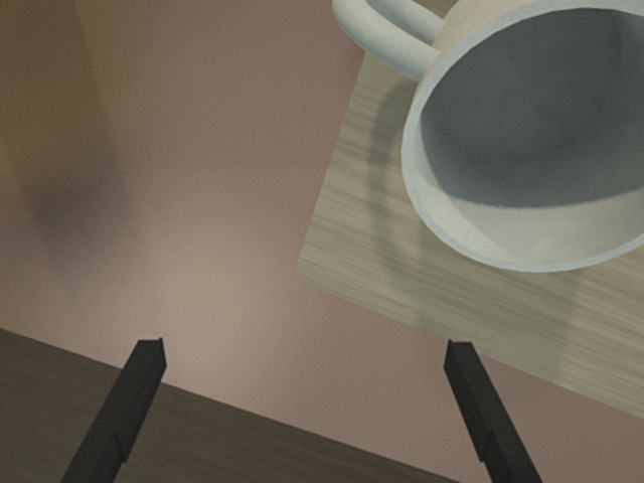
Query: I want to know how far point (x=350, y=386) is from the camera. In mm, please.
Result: 337
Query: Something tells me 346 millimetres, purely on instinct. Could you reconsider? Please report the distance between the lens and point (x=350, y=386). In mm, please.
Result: 337
